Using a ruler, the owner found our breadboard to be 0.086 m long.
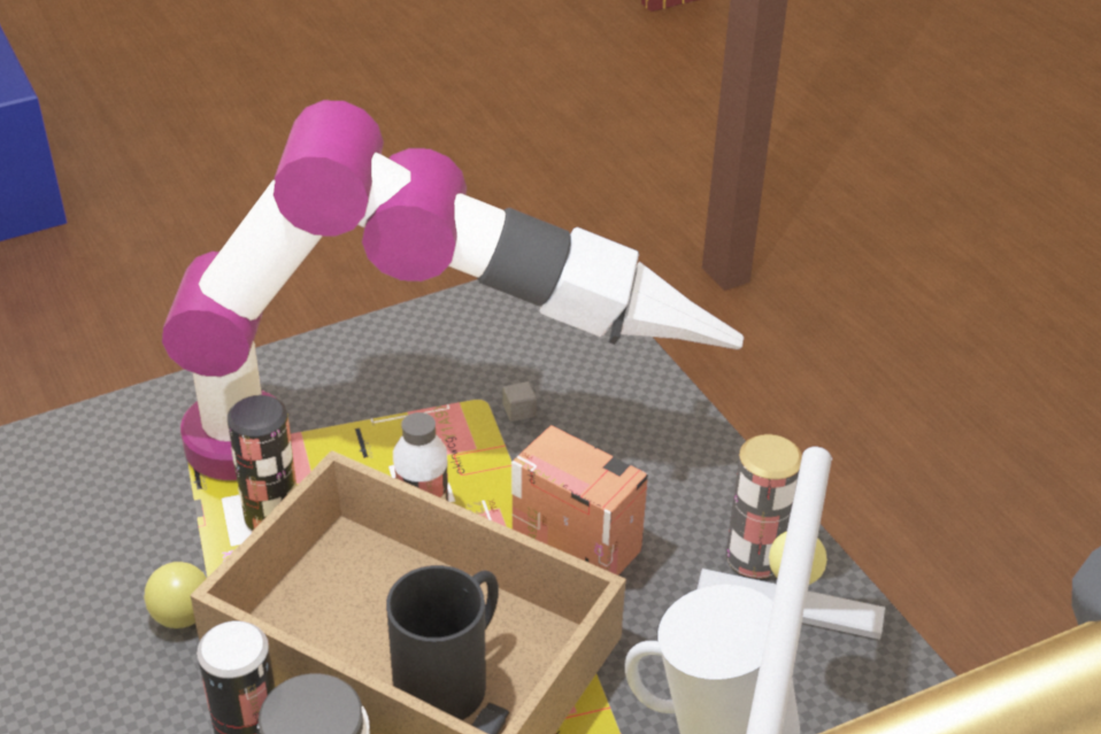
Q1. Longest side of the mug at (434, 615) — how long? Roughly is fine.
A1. ~0.1 m

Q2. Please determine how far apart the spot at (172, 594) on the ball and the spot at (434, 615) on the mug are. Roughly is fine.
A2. ~0.2 m

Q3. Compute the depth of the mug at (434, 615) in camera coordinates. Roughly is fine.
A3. ~1.3 m

